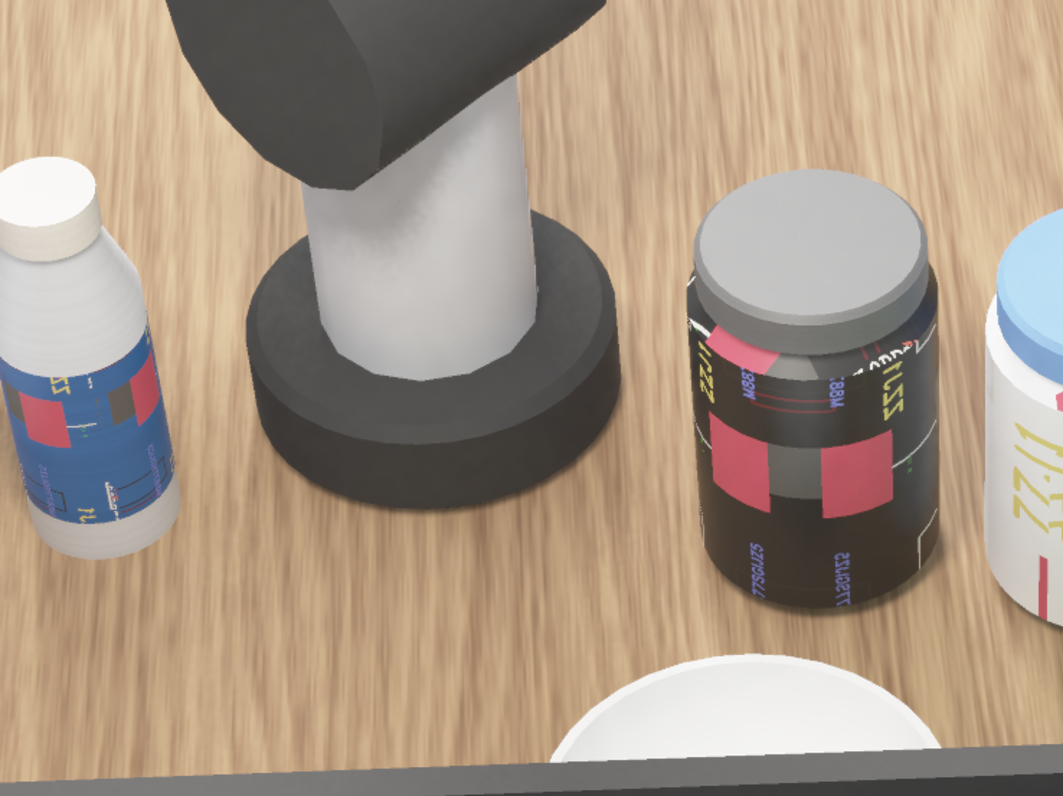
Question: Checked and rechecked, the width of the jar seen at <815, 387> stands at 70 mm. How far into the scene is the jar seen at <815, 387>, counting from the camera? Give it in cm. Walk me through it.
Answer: Physical size ≈ 7.0 cm (from the question)
Edge pixels: (692, 395), (938, 381)
Size in the image = √((938 - 692)² + (395 - 381)²) = 246 px
Focal length ≈ 4240 px
Distance from the camera = focal length × physical size / size in the image = 4240 × 7.0 / 246 = 120.7 cm
